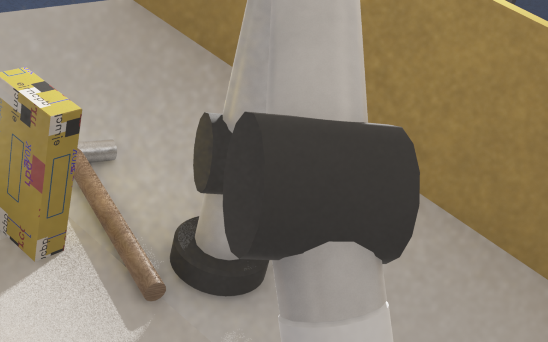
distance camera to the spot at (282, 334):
502 mm
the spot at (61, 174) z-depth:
873 mm
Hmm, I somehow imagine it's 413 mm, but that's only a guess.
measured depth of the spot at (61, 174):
873 mm
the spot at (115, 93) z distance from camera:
1262 mm
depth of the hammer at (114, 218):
966 mm
